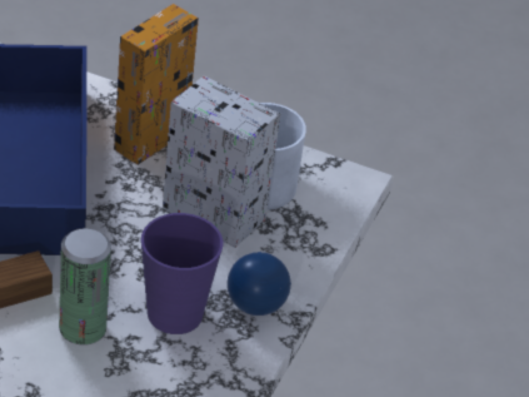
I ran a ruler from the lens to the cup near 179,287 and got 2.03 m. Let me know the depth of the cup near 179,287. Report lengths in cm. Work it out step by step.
Distance from the camera ≈ 203.0 cm (given)
No estimate is needed, so the answer is 203.0 cm.
